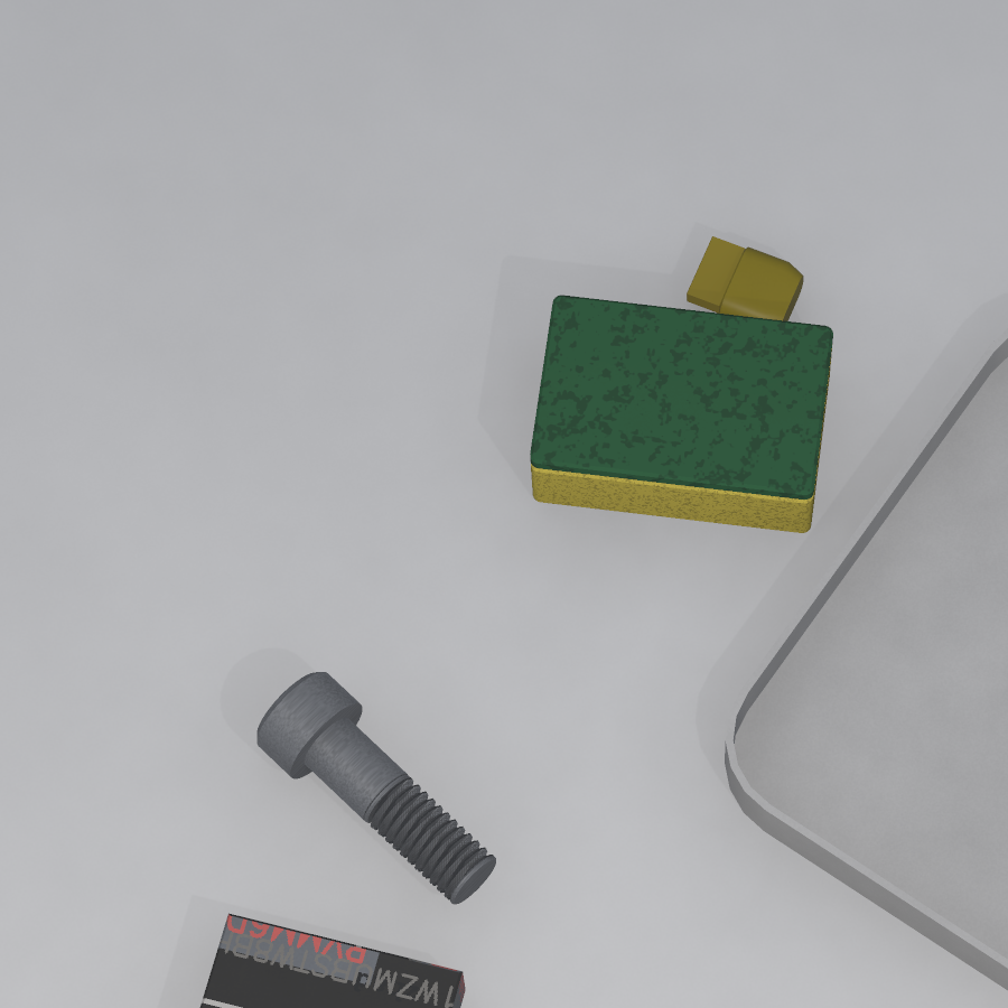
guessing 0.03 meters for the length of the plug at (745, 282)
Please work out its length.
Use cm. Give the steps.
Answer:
Depth ≈ 146.7 cm
Endpoints: (699, 267), (795, 303)
Span in the image = √((795 - 699)² + (303 - 267)²) = 103 px
Focal length ≈ 4570 px
Real span = depth · span in the image / focal length = 146.7 · 103 / 4570 = 3.3 cm
